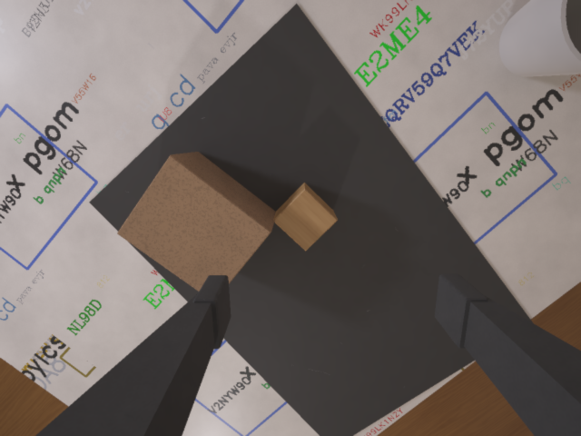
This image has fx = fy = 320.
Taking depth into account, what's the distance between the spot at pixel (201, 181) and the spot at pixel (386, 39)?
0.201 meters.
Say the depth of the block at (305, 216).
0.273 meters.
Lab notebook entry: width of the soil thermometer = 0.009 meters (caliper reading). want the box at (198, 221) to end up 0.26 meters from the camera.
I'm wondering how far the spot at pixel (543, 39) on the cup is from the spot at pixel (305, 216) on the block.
0.208 meters.
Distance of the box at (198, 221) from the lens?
0.247 meters.
